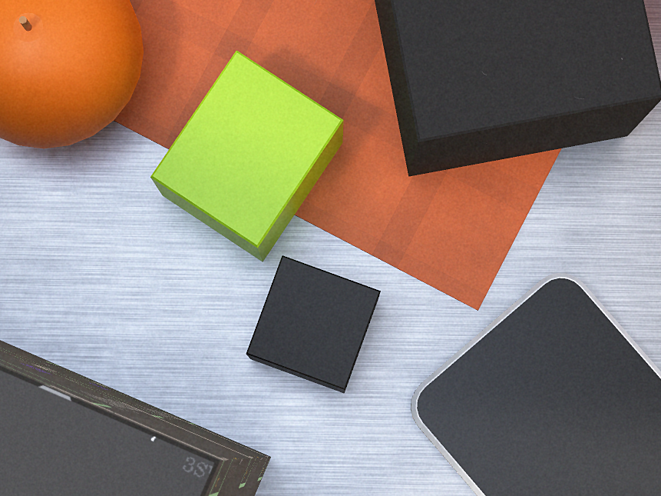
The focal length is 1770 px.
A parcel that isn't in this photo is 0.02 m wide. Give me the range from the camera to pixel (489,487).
about 0.62 m
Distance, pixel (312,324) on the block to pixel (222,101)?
about 0.08 m
